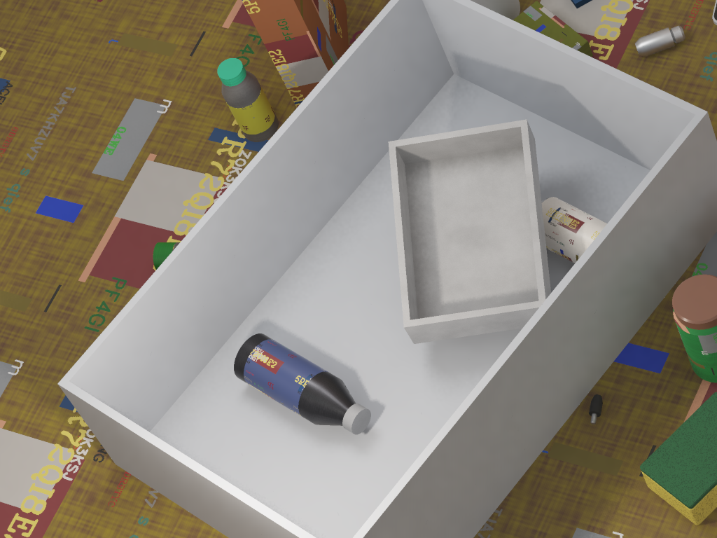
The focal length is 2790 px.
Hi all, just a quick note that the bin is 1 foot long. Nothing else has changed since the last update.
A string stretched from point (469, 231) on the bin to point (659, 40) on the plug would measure 1.5 feet.
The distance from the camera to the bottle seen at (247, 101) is 14.3 feet.
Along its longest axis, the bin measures 1 foot.
